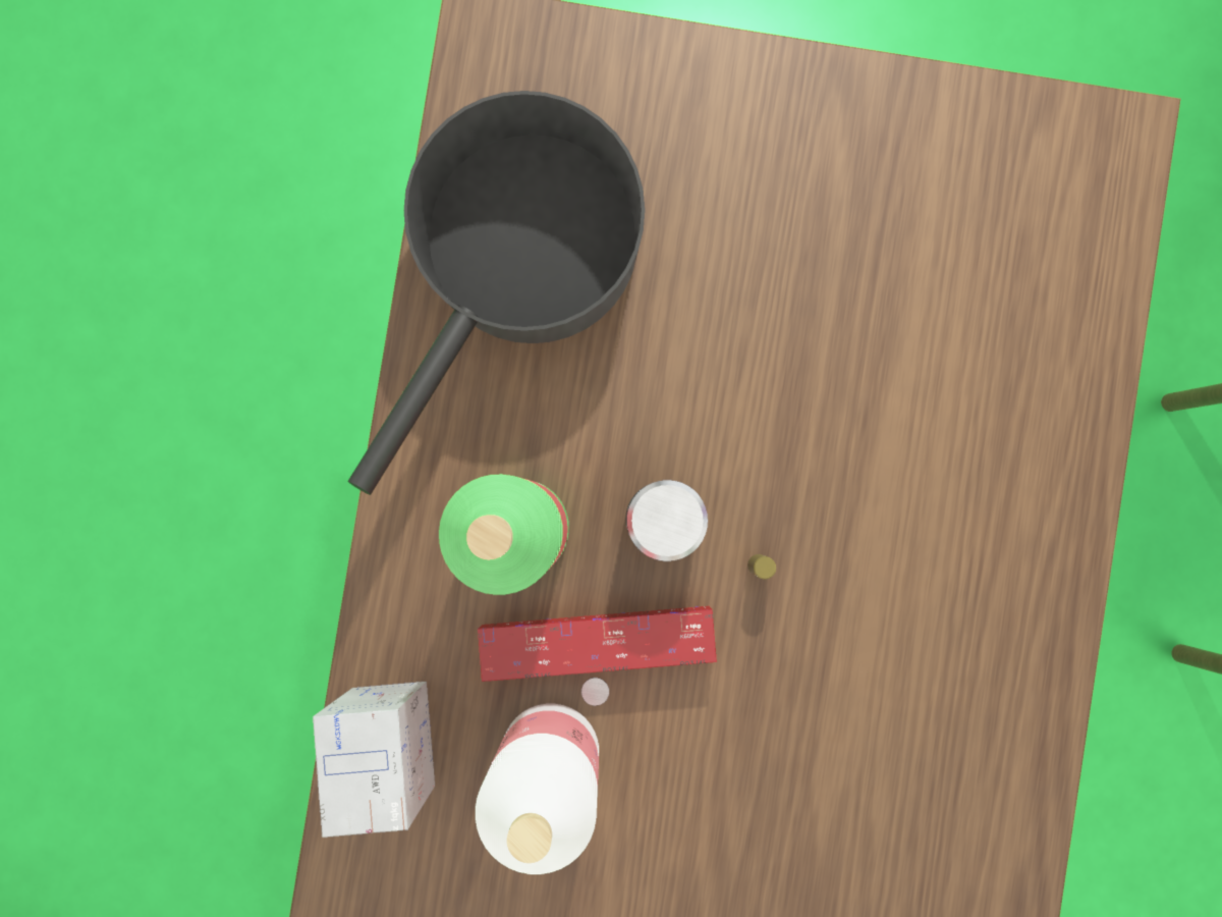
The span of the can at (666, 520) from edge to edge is 66 mm.
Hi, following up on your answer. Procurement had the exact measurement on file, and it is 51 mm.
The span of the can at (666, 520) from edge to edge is 51 mm.
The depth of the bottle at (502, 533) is 692 mm.
